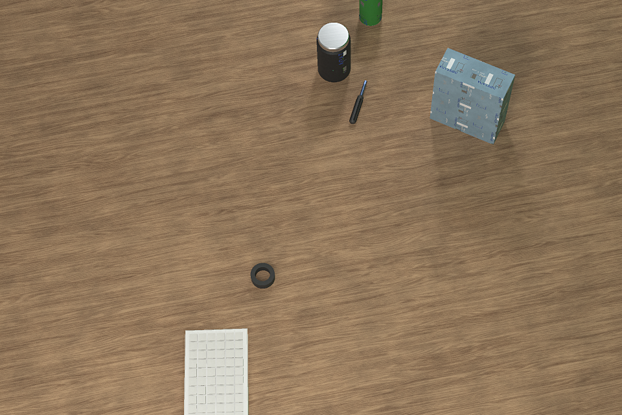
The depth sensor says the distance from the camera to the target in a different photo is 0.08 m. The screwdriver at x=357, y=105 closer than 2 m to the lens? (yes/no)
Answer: No
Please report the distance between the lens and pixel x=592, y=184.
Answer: 2.82 m
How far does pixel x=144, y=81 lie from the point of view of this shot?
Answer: 2.96 m
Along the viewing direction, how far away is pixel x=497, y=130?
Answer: 2.83 m
